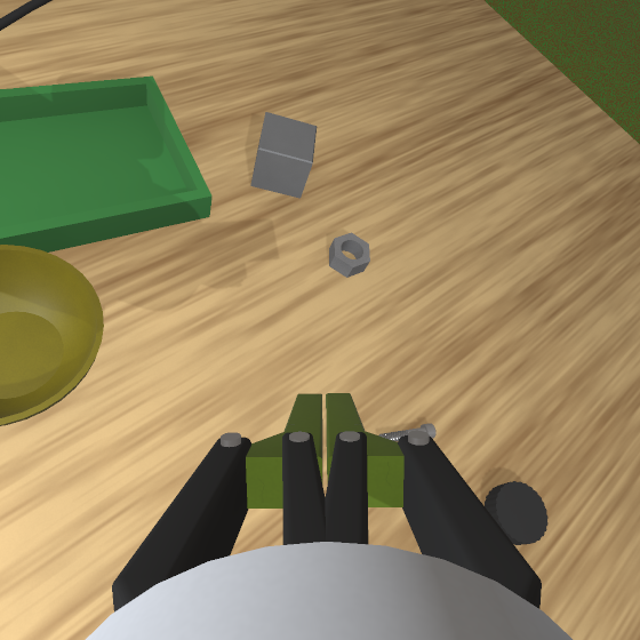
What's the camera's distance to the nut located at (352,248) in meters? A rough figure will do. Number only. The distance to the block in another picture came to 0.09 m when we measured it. 0.35
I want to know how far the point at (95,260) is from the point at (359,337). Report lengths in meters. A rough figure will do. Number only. 0.17
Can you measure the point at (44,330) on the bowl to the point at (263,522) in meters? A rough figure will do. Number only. 0.16
